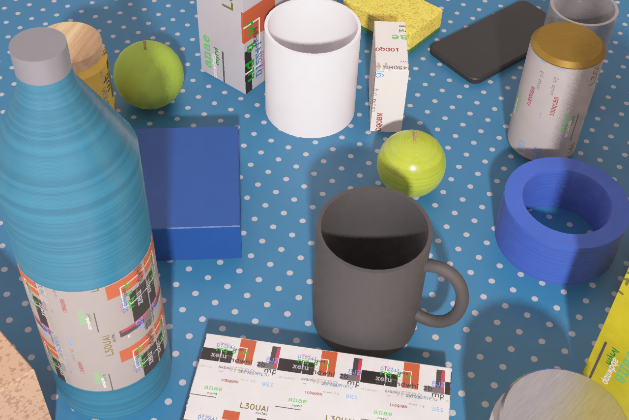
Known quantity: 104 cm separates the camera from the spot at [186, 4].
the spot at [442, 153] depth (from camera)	82 cm
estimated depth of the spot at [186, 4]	104 cm
